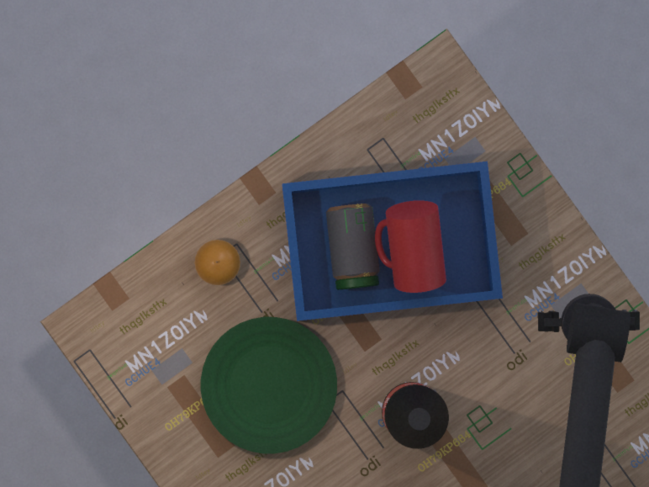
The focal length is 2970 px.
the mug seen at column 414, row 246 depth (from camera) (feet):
14
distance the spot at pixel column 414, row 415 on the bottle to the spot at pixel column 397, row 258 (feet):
1
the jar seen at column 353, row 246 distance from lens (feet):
14
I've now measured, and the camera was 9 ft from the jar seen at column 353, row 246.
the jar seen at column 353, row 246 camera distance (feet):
9
